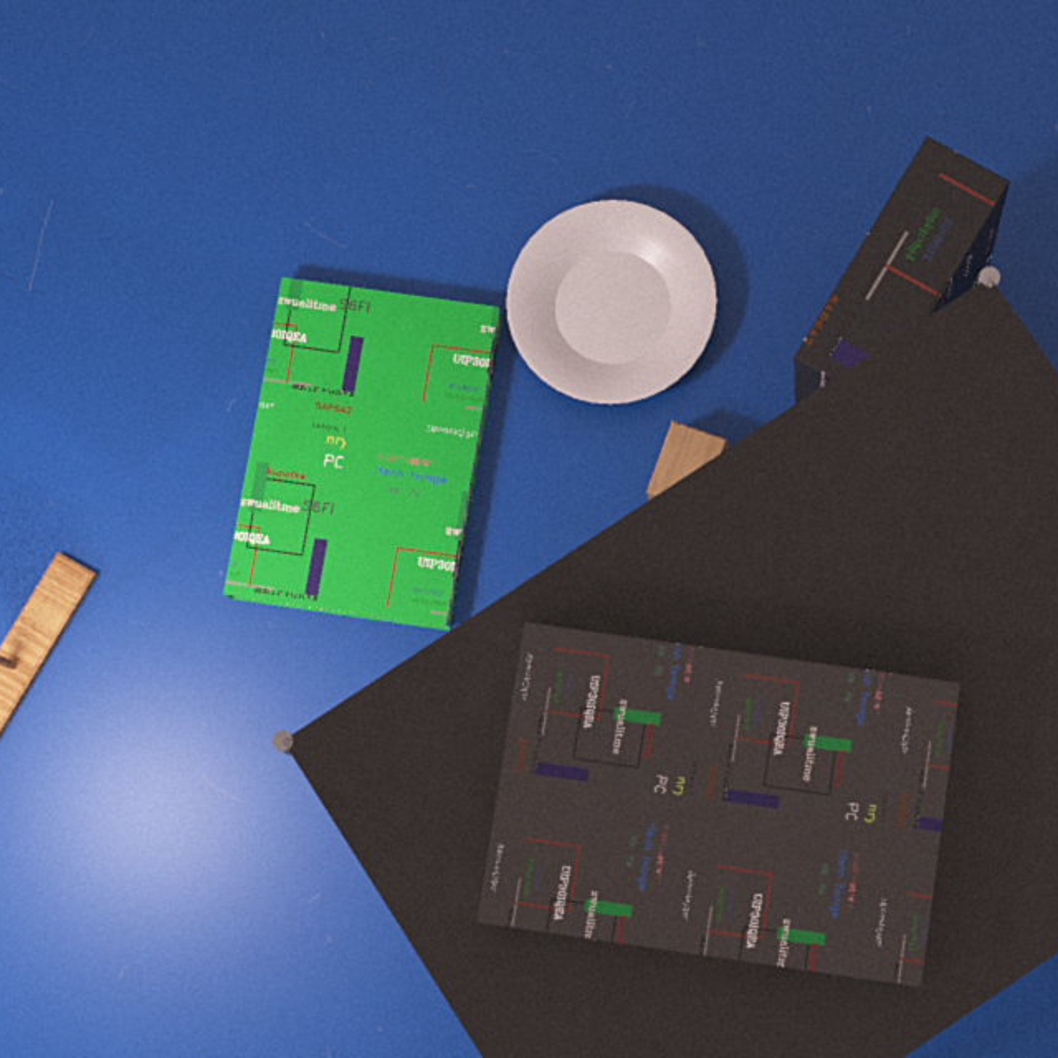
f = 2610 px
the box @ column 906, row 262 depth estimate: 1558 millimetres.
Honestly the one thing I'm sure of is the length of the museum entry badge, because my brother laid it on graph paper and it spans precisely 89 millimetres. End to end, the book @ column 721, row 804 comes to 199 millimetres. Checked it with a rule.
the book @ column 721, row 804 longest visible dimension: 199 millimetres.
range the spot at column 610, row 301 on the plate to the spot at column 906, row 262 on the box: 289 millimetres.
